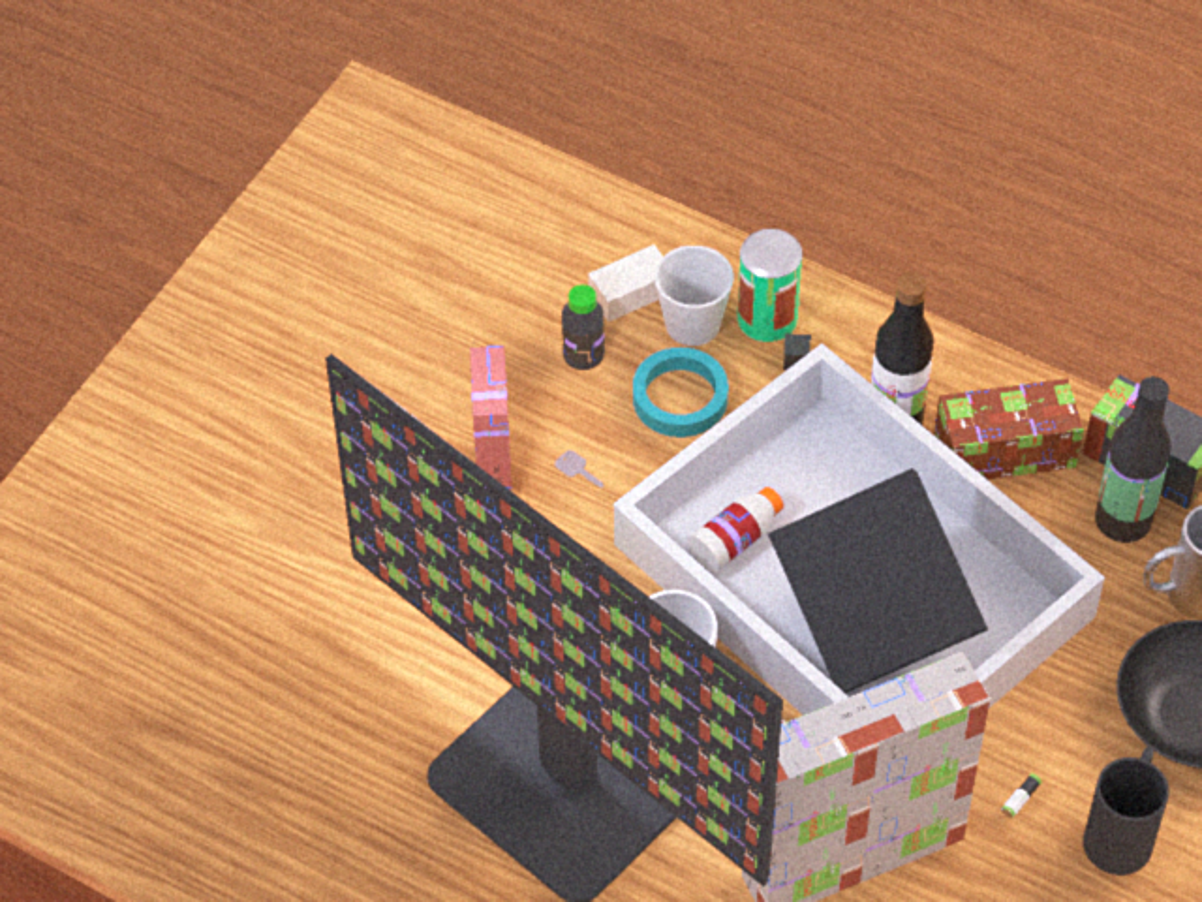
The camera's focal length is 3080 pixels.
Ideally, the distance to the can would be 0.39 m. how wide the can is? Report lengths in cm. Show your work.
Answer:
Depth: about 328.4 cm
Edge pixels: (739, 285), (799, 285)
Apparent span = 799 - 739 = 60 px
True span = depth * apparent span / focal length = 328.4 * 60 / 3080 = 6.4 cm
